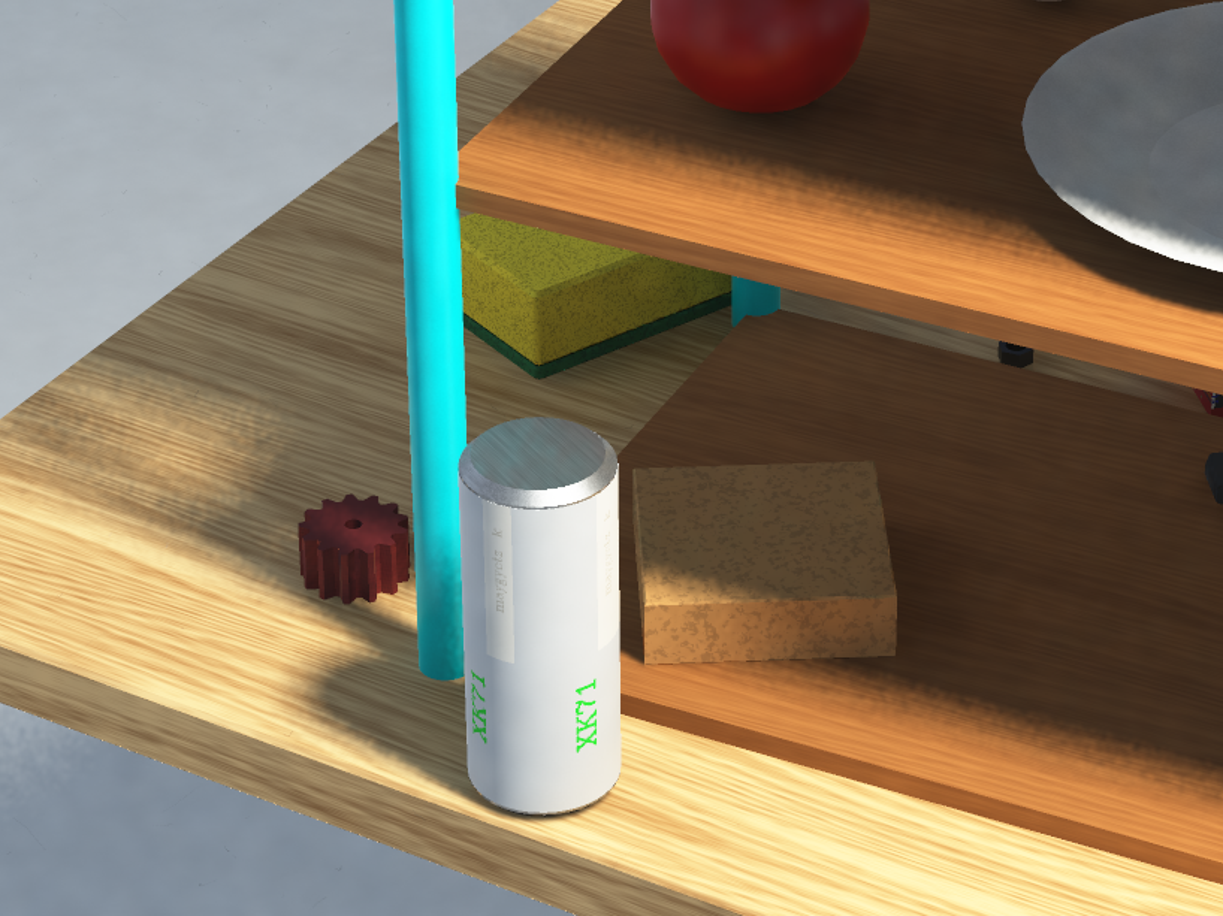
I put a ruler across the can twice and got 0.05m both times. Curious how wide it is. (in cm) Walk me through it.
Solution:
Physical size = 5.0 cm (given)
Answer: 5.0 cm
